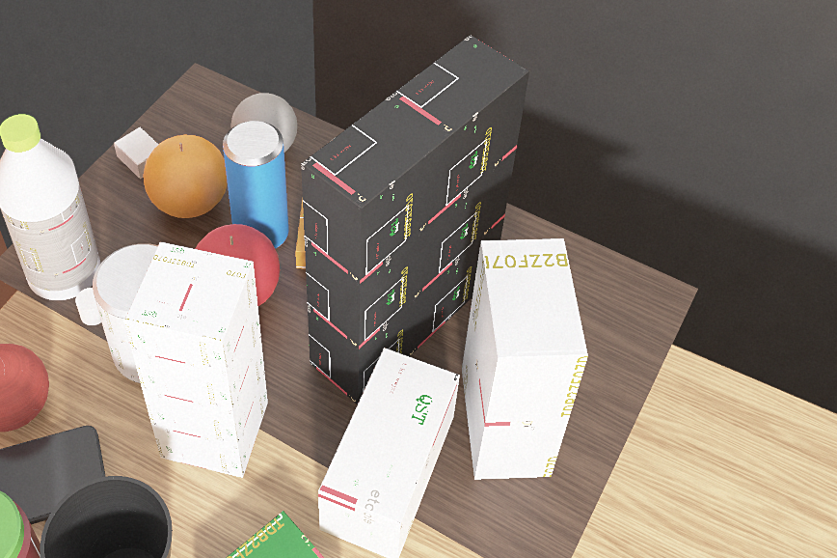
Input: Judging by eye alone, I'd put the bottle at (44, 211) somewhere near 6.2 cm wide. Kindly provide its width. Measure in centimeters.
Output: 6.6 cm
